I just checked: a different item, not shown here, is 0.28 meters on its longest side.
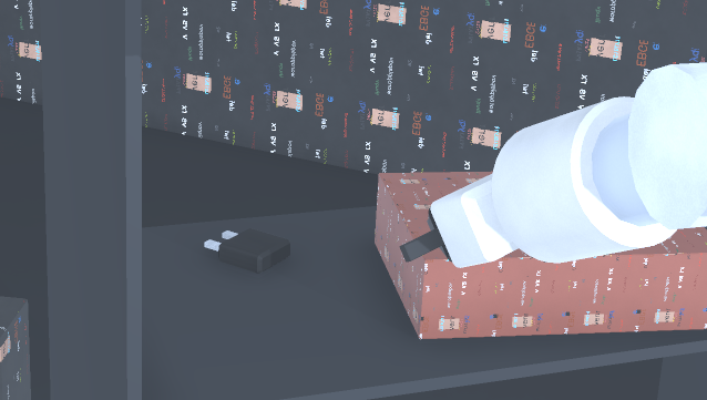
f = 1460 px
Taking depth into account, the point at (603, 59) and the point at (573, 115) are 2.97 meters apart.
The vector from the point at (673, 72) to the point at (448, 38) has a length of 3.17 meters.
